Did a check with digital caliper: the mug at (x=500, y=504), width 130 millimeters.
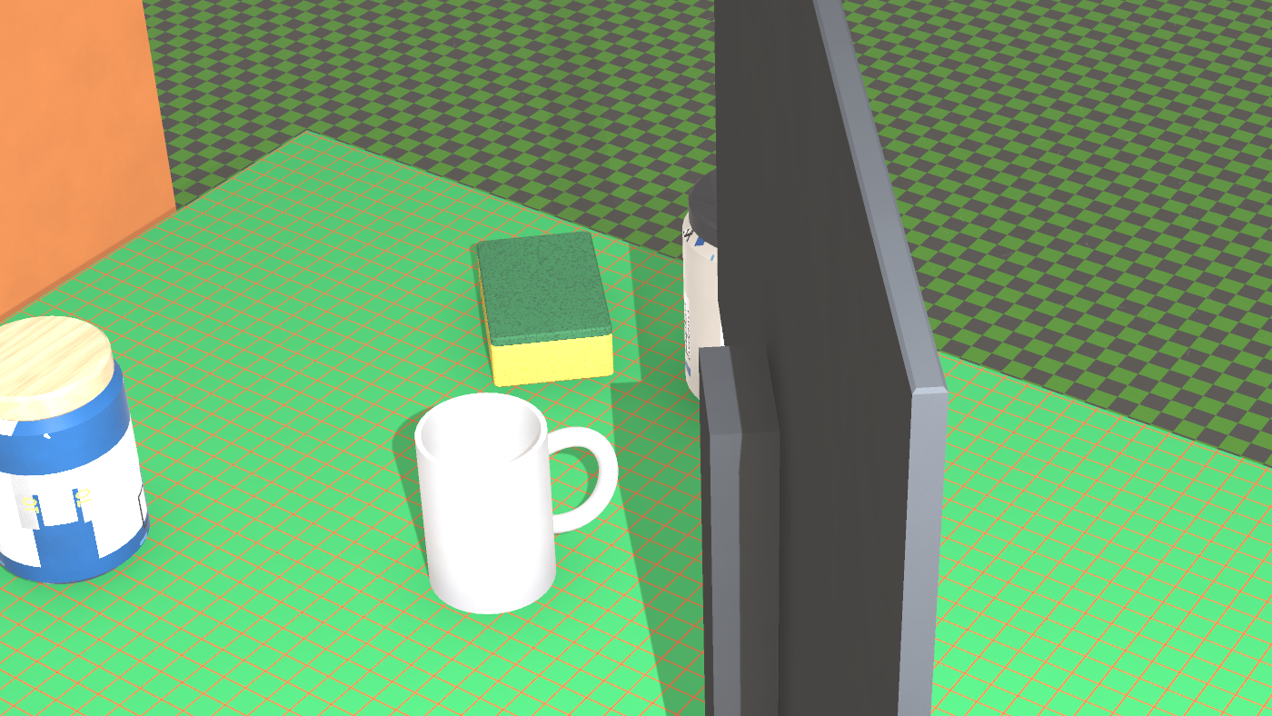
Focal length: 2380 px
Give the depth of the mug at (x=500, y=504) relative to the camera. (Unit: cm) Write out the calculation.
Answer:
Real size ≈ 13.0 cm, as given
Edge pixels: (423, 510), (614, 490)
Apparent size = √((614 - 423)² + (510 - 490)²) = 192 px
Depth = focal length · real size / apparent size = 2380 · 13.0 / 192 = 161.1 cm
